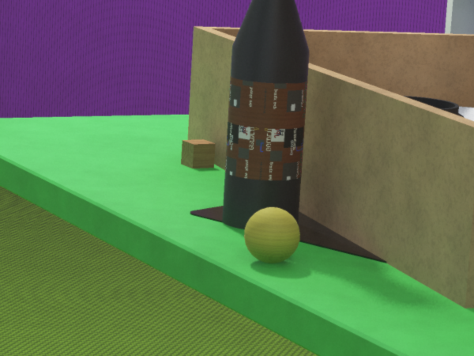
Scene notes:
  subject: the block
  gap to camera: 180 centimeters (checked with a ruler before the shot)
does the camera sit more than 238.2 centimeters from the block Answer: no
